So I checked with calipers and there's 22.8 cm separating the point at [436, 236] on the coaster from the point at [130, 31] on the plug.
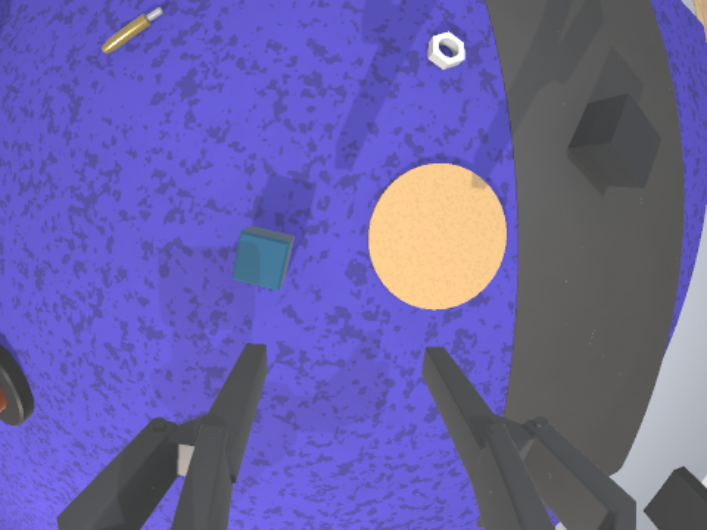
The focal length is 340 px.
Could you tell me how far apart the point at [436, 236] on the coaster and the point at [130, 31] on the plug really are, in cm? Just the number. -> 22.8
